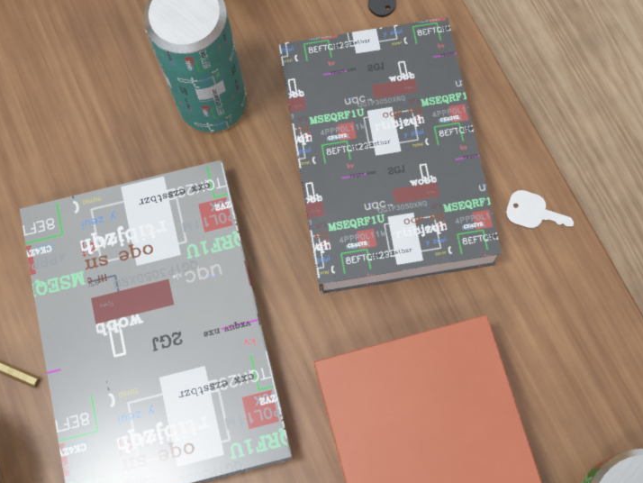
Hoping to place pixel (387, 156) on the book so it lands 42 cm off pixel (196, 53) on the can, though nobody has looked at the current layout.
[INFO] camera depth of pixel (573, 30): 144 cm
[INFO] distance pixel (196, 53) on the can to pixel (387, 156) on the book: 16 cm
